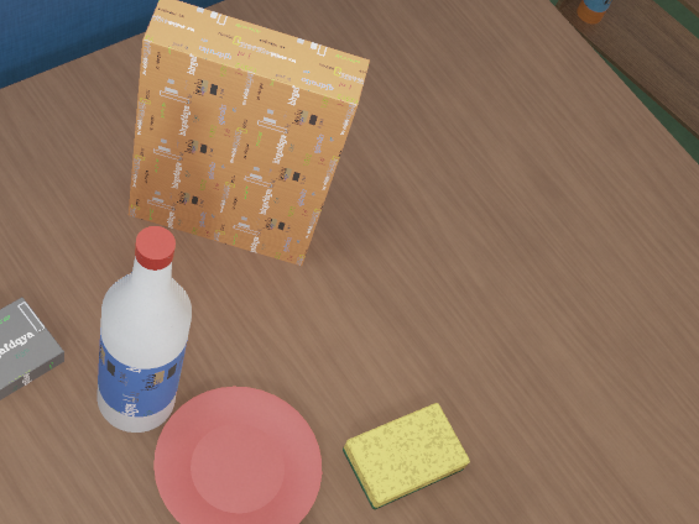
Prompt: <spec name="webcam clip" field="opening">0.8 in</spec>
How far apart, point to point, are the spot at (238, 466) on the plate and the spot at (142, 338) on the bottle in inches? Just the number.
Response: 8.8

